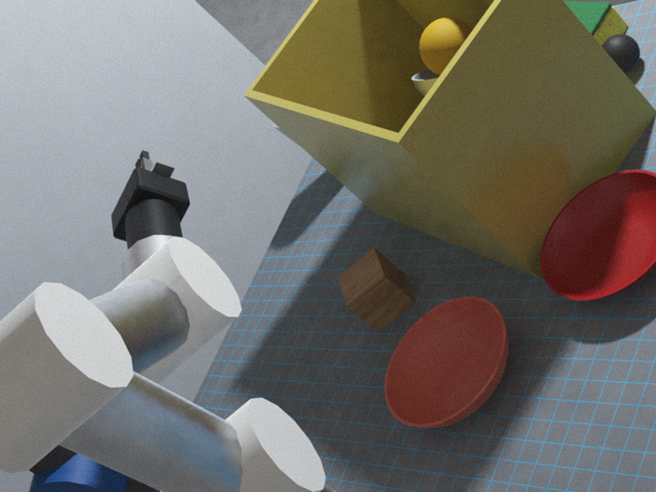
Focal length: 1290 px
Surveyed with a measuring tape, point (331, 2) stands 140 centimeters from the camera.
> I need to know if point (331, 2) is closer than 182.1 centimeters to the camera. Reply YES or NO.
YES
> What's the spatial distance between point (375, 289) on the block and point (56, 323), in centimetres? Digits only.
51.3
